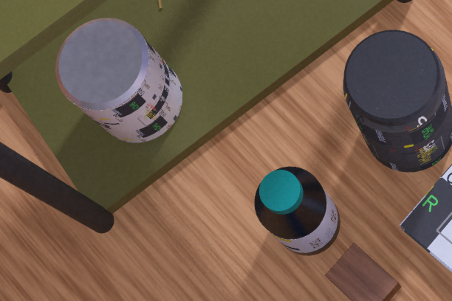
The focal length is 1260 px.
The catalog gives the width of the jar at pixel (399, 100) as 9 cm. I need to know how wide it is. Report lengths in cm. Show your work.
Real size = 9.0 cm (from the question)
No estimate is needed, so the answer is 9.0 cm.
